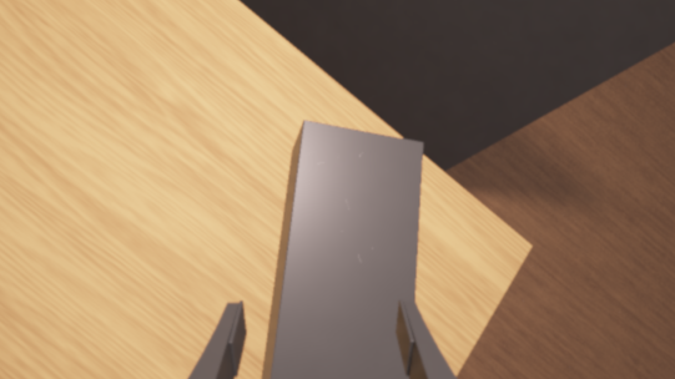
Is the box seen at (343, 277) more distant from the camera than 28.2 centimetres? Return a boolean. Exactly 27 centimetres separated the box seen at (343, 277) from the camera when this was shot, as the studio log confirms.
false
